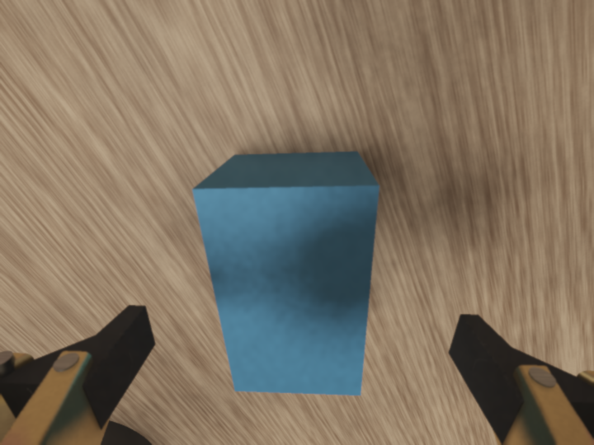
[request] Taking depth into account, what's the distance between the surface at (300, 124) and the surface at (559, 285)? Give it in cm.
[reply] About 15.4 centimeters.
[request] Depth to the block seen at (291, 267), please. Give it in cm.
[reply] About 9.3 centimeters.
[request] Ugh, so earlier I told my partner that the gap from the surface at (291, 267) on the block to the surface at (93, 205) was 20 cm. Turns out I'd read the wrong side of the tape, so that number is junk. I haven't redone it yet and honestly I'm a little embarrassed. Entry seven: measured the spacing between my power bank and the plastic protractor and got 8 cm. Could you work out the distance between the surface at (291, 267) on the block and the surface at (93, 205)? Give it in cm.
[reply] About 11.3 centimeters.
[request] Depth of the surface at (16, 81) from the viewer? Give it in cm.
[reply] About 11.8 centimeters.
